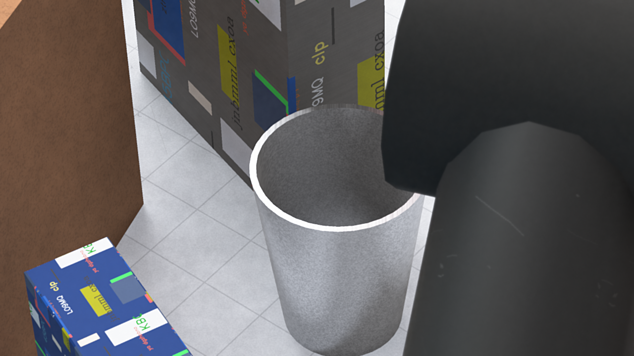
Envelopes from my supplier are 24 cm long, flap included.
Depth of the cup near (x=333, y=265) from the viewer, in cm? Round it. 113 cm
